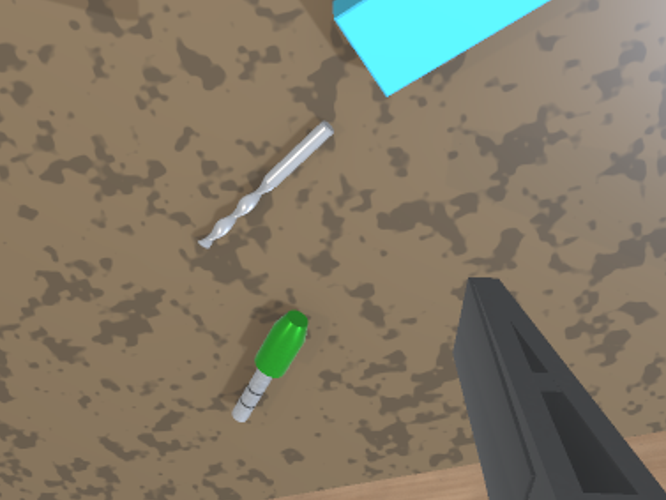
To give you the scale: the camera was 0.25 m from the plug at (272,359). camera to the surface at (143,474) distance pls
The depth is 0.304 m.

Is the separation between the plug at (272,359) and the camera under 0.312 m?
yes

